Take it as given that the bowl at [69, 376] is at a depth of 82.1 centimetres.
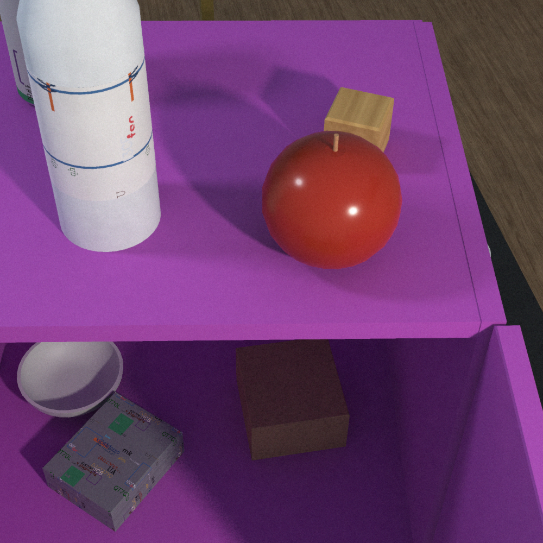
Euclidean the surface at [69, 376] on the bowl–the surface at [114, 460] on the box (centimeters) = 11.6
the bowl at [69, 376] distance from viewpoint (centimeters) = 82.1
